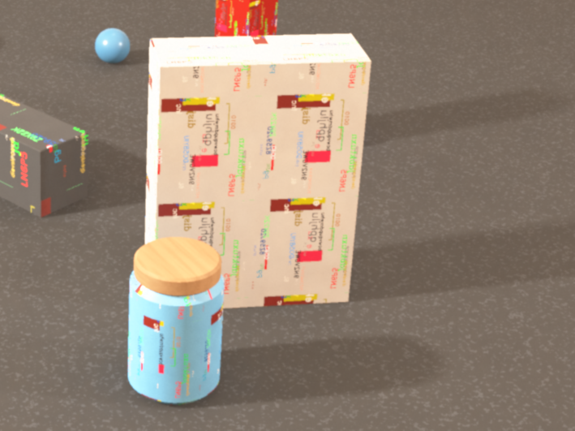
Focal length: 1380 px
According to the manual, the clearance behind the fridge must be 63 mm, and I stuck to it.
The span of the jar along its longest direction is 123 mm.
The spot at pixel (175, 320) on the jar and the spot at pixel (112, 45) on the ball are 668 mm apart.
